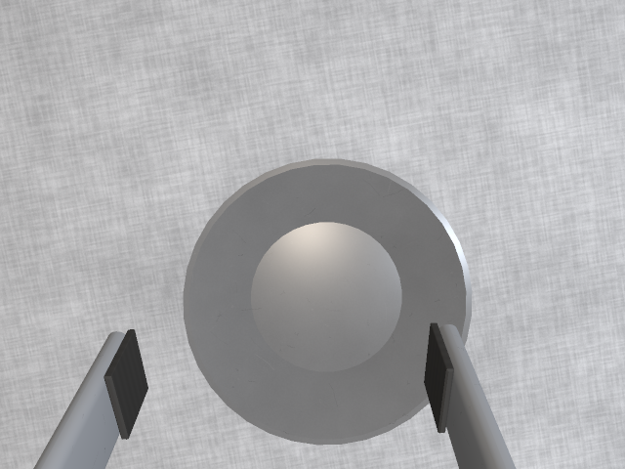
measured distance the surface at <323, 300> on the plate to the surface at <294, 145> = 8.5 cm
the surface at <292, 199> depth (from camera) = 25.5 cm
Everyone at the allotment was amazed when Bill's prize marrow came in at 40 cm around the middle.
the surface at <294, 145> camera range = 26.6 cm
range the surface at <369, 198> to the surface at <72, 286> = 16.7 cm
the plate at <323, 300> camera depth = 26.7 cm
